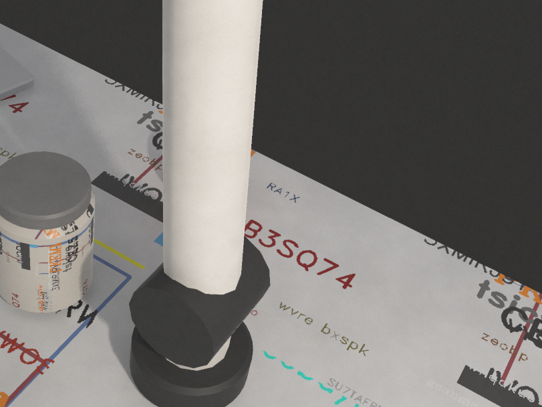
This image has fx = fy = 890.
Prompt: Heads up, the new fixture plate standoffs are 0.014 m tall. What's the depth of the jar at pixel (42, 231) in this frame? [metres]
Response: roughly 0.659 m

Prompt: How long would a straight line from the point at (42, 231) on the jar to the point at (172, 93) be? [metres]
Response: roughly 0.205 m

